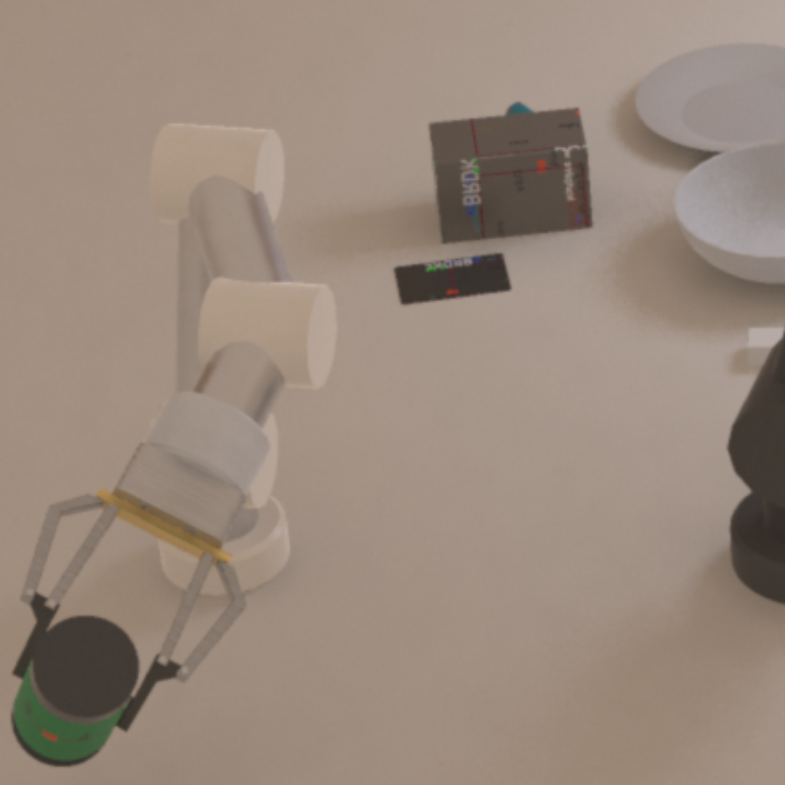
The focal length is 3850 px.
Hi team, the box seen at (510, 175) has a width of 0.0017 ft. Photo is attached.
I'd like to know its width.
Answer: 0.0017 ft can't be right. It looks like about 0.4 ft.
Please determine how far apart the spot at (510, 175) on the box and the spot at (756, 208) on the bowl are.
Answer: roughly 0.6 ft
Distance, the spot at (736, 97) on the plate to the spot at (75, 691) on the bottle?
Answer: roughly 3.4 ft
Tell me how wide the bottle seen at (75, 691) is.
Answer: roughly 0.2 ft
